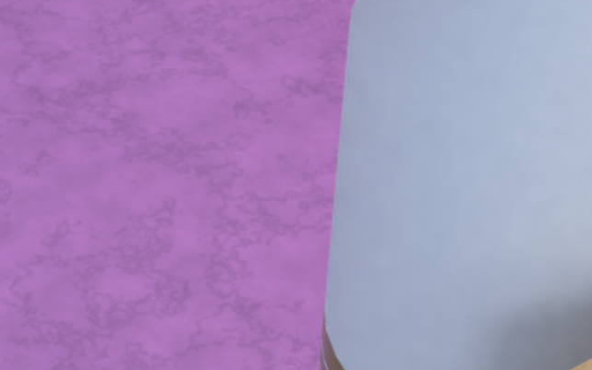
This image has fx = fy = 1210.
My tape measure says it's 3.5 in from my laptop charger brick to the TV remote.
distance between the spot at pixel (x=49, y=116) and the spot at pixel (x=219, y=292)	18.1 in
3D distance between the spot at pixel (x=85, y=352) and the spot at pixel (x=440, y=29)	49.4 in
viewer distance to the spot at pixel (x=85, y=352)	56 in
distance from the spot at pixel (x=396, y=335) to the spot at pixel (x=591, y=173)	2.4 in
